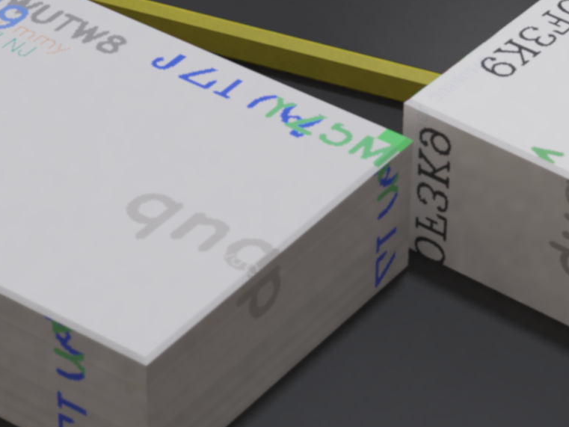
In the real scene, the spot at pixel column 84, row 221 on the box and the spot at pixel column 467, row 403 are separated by 7 centimeters, point to point.
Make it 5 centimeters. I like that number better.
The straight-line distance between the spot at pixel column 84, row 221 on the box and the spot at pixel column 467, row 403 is 7 centimeters.
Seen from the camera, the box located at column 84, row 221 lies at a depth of 48 centimeters.
